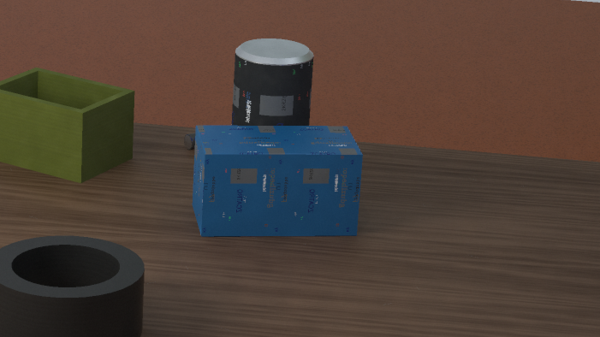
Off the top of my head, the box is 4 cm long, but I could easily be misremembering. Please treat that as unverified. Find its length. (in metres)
Around 0.13 metres.
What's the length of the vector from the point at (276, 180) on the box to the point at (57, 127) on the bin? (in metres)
Around 0.22 metres.
